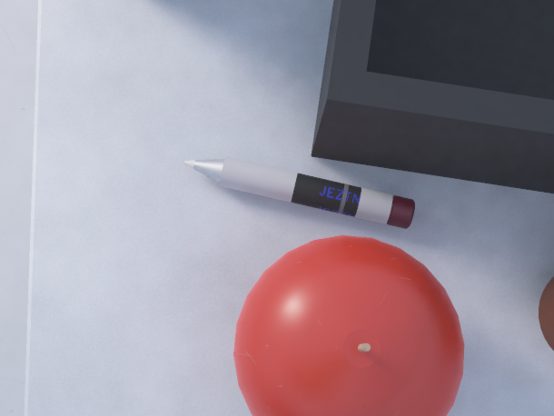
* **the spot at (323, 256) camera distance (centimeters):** 27
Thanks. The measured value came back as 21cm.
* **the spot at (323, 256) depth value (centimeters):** 21
